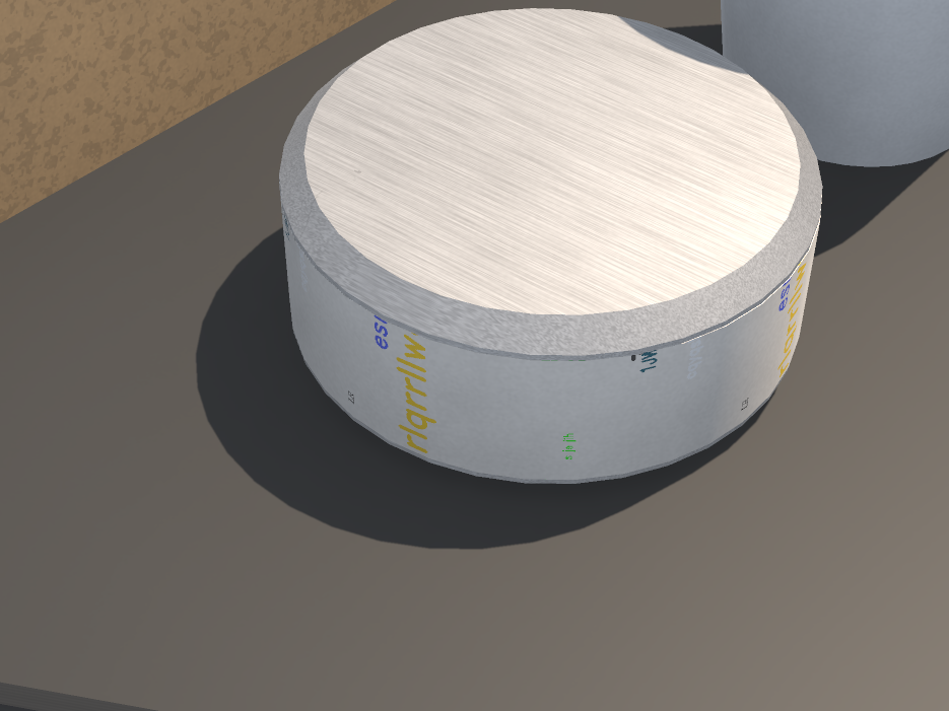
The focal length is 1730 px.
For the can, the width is 8 cm.
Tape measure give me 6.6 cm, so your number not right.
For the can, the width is 6.6 cm.
